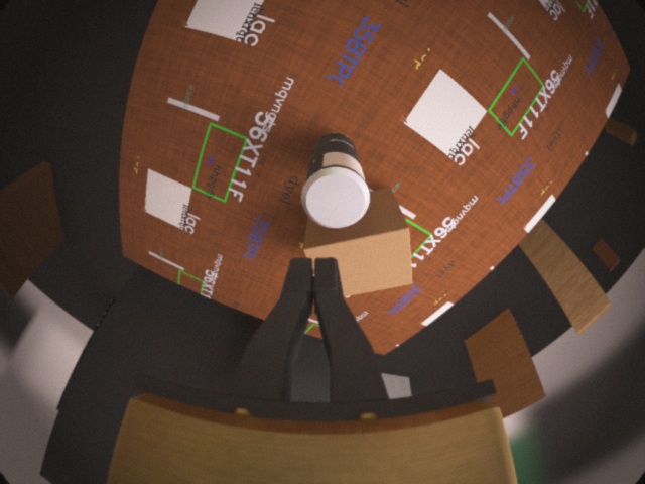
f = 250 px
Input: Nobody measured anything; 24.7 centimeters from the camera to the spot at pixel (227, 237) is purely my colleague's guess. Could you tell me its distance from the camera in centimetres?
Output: 37.9
